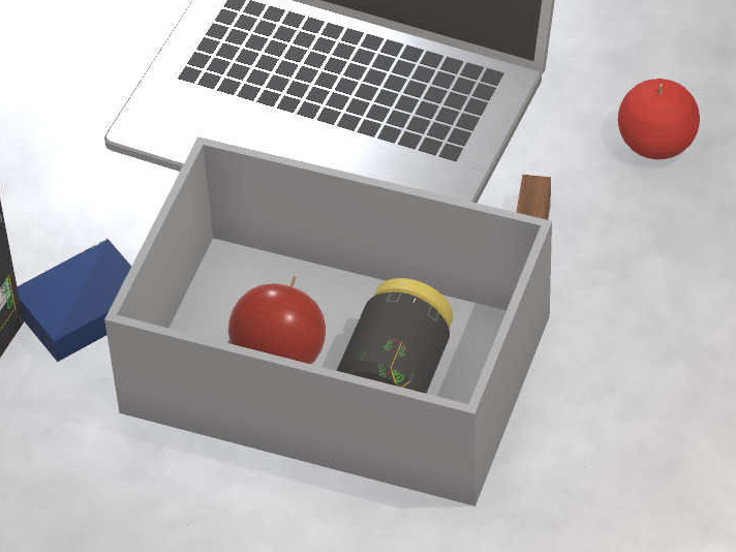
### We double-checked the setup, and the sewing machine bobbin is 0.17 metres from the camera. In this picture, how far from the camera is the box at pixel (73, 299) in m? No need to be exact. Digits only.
2.4

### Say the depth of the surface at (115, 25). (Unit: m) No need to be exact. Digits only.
2.7

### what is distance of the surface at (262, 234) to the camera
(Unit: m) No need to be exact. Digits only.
2.5

